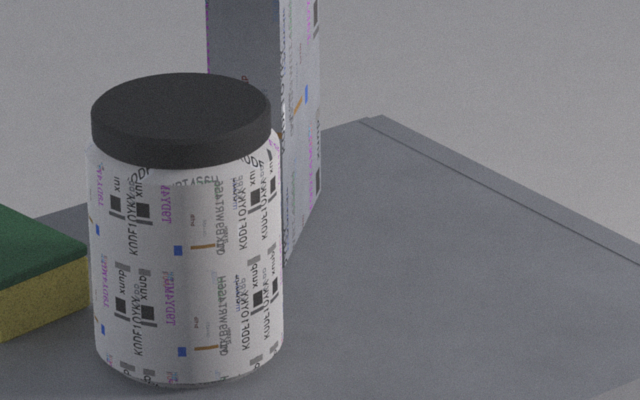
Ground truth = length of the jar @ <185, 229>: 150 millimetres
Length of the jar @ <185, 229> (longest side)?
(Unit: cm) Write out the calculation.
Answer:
Actual size = 15.0 cm, as given
There's nothing to calculate: the length is 15.0 cm.
